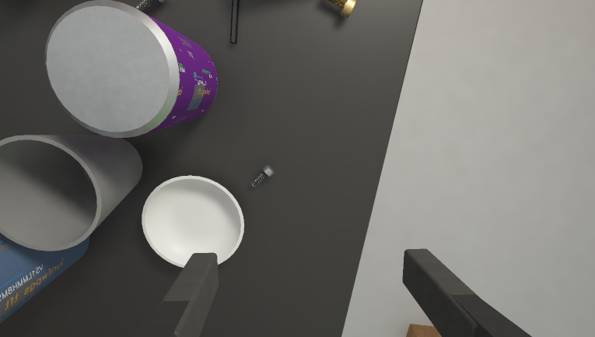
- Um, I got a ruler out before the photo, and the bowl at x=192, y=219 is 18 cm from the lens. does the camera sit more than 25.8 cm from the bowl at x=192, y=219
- No
